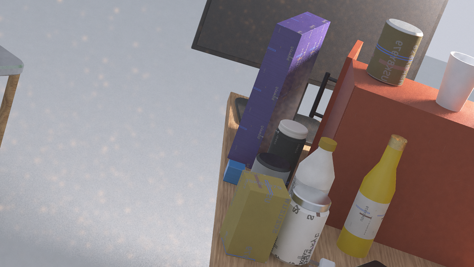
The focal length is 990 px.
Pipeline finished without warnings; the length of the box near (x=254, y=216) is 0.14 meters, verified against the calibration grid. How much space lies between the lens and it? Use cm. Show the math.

True span ≈ 14.0 cm (as stated)
Endpoints: (239, 257), (270, 176)
Span in the image = √((270 - 239)² + (257 - 176)²) = 87 px
Distance = focal length × true span / span in the image = 990 × 14.0 / 87 = 159.3 cm
